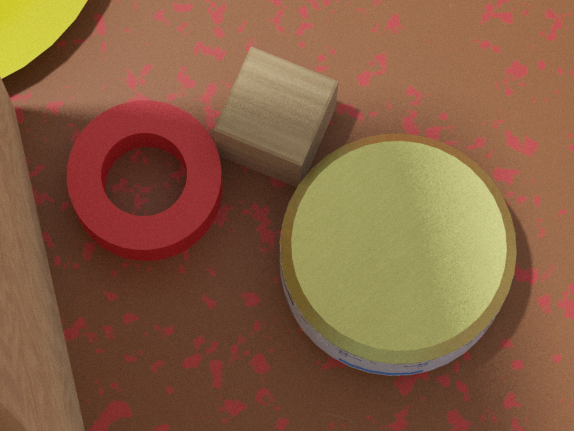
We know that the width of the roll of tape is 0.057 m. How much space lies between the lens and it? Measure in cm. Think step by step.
Physical size = 5.7 cm (your figure)
Edges: (68, 193), (220, 168)
Size in pixels = sqrt((220 - 68)**2 + (193 - 168)**2) = 154 px
Focal length ~ 1920 px
Depth = focal length * physical size / size in pixels = 1920 * 5.7 / 154 = 71.1 cm
